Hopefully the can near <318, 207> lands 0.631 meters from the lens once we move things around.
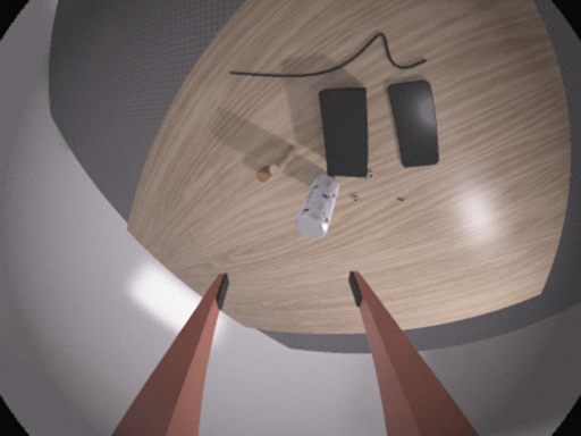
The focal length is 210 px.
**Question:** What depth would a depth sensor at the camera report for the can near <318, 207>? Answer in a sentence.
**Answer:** That's 0.33 meters.

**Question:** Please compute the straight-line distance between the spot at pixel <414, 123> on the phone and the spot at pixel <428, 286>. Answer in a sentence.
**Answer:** That's roughly 0.492 meters.

